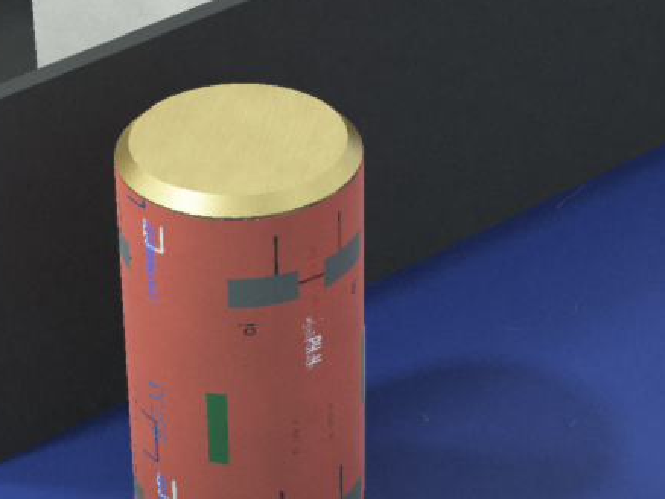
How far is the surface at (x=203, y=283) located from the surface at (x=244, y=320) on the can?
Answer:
1.5 centimeters
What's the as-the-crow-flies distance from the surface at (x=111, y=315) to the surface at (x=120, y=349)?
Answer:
1.4 centimeters
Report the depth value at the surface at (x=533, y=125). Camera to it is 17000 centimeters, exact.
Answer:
I think there's been a mix-up: it looks like 87.3 centimeters, not 17000 centimeters.
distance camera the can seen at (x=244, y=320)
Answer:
68.4 centimeters
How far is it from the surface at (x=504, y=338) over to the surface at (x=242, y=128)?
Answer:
16.3 centimeters
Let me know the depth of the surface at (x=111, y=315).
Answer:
78 centimeters
